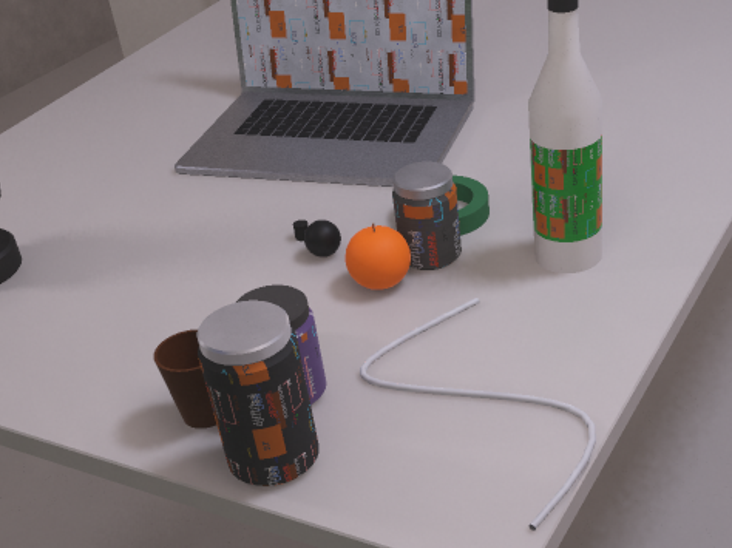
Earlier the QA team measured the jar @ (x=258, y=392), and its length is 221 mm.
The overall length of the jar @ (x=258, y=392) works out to 221 mm.
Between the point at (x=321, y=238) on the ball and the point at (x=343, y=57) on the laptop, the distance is 596 mm.
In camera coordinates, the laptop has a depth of 2190 mm.
